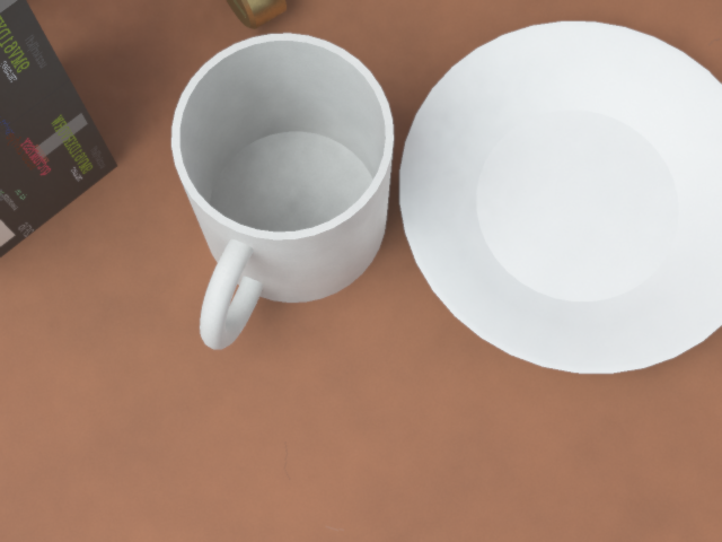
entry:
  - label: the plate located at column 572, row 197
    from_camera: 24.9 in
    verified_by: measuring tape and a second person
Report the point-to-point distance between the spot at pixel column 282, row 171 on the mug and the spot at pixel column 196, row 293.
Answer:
A straight line from the spot at pixel column 282, row 171 on the mug to the spot at pixel column 196, row 293 would be 3.3 in long.
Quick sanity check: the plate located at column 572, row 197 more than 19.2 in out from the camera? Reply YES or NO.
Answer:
YES
